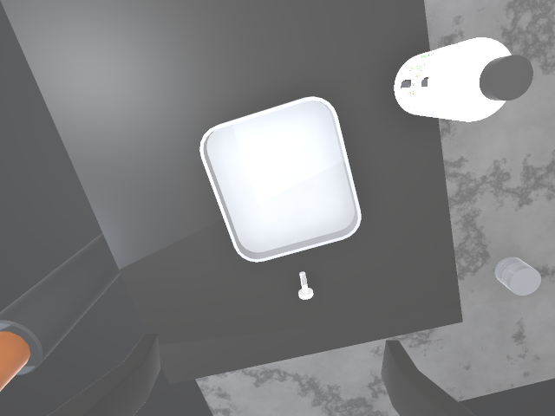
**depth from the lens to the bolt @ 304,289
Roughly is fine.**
Looks like 46 centimetres.

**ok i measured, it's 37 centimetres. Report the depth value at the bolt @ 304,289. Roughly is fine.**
Based on your figure, 37 centimetres.

